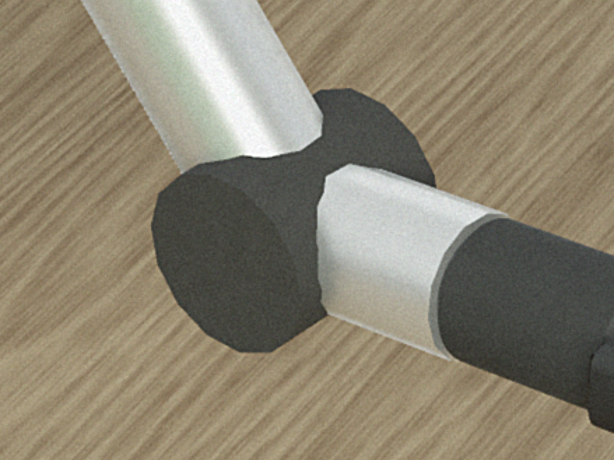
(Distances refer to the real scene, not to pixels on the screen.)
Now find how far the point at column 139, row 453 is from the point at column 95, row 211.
That's roughly 0.15 meters.
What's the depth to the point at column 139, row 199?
Its depth is about 1.82 meters.
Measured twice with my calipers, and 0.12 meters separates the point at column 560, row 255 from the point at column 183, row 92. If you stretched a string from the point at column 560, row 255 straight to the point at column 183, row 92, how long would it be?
Straight line: 0.12 meters.
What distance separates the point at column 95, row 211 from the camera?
The depth is 1.75 meters.
